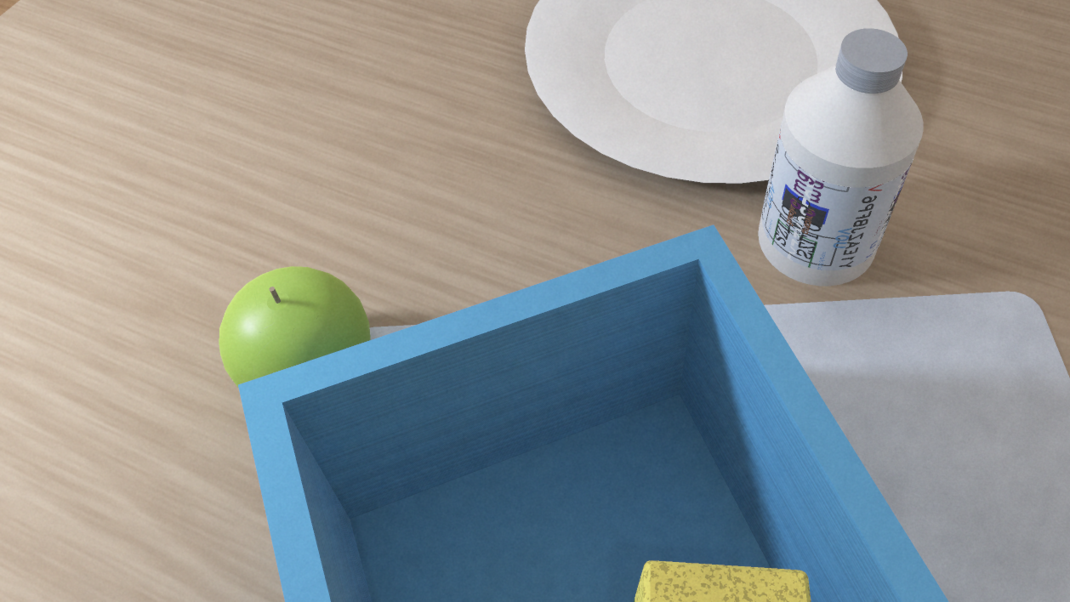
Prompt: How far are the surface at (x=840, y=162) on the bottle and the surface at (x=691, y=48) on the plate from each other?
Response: Just about 21.9 cm.

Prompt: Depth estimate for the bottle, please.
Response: It's 44.9 cm away.

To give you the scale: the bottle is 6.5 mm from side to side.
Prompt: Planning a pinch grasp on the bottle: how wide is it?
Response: Roughly 6.5 cm. The 6.5 mm figure must have the wrong number or unit.

